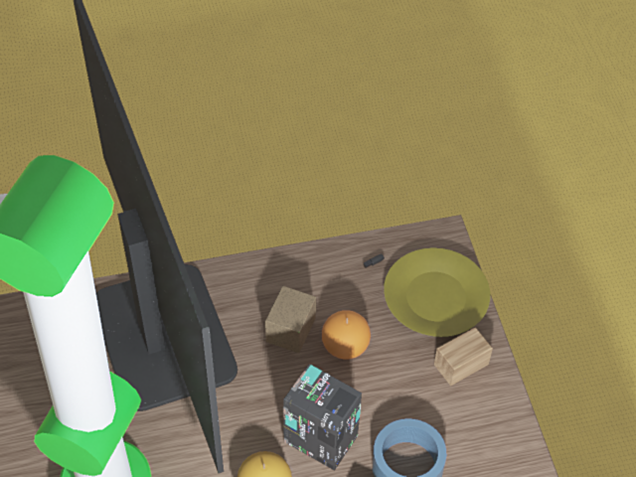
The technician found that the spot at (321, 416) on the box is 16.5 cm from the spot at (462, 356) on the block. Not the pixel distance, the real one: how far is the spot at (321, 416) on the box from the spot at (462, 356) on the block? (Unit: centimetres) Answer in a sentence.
I get 16.5 cm.
